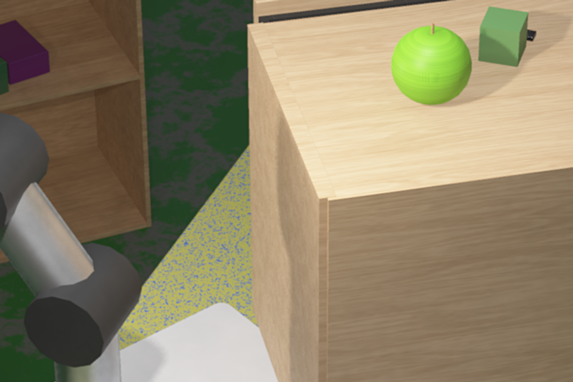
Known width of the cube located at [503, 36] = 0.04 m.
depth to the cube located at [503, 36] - 2.08 m
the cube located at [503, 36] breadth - 0.04 m
